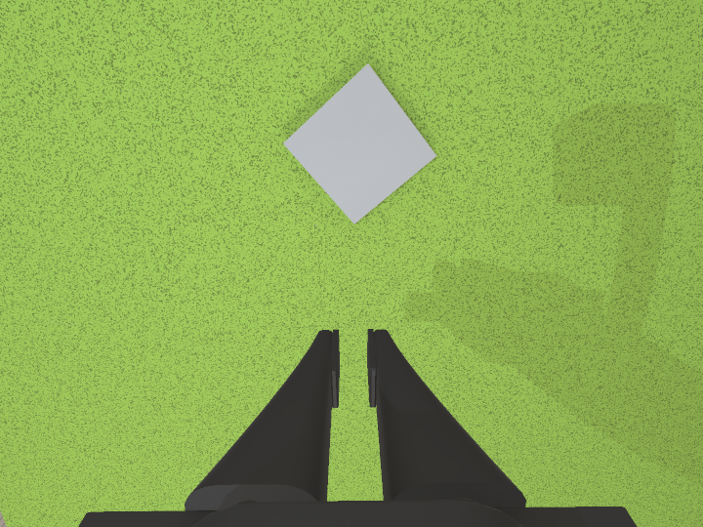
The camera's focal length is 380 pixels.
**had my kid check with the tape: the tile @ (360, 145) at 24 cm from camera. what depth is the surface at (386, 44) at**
22.7 cm

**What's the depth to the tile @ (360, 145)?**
24 cm

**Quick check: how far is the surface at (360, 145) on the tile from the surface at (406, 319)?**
13.6 cm

